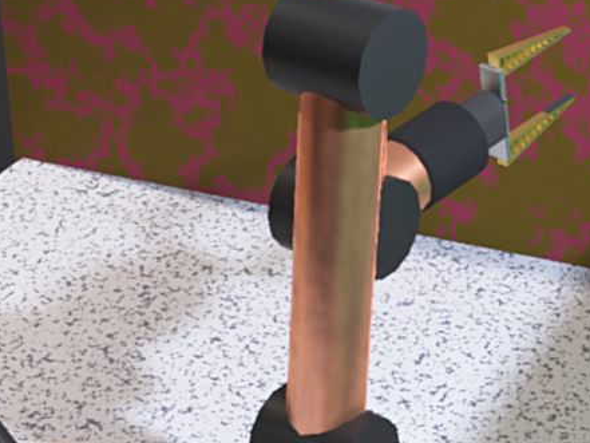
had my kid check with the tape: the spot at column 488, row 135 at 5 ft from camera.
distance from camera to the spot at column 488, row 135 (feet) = 5
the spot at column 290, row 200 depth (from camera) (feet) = 5
